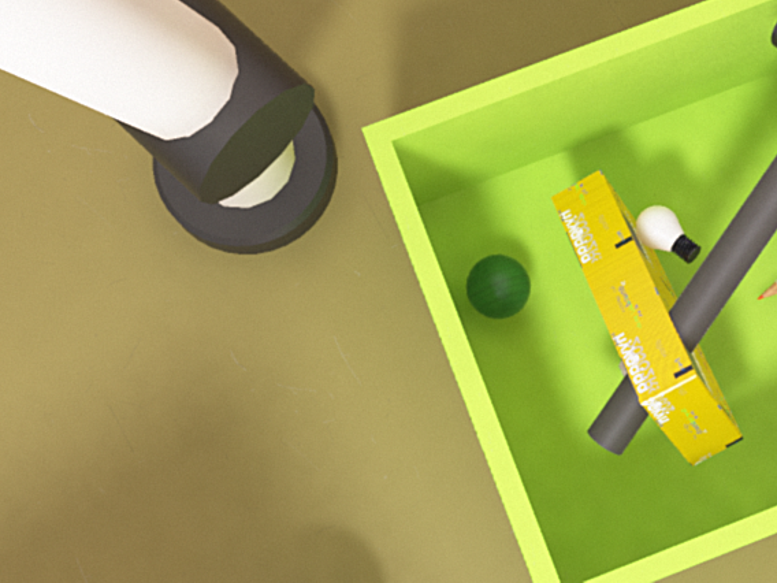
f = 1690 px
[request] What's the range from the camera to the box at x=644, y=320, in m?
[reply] around 0.988 m
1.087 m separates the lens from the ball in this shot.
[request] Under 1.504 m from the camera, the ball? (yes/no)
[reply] yes
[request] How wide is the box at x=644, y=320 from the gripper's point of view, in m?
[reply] around 0.041 m
